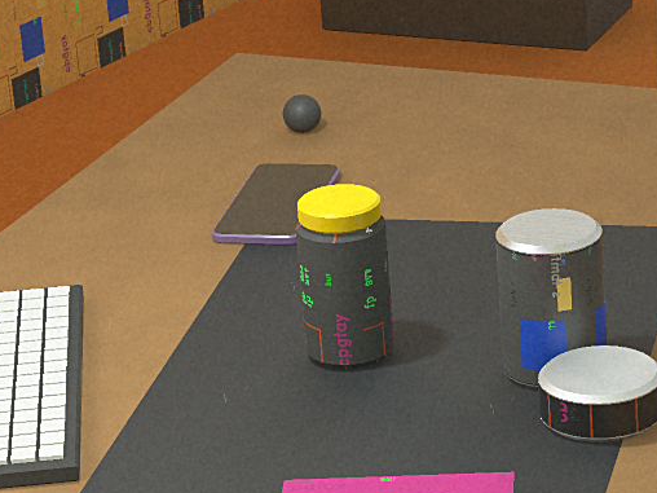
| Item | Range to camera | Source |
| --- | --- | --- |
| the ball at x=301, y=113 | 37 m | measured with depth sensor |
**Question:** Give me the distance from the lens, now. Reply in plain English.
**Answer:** It looks closer to 2.52 m, so I'd double-check that 37 m.

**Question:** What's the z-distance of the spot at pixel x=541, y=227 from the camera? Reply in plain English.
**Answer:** It's about 2.03 m away.

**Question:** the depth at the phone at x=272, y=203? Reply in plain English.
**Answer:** 2.37 m, roughly.

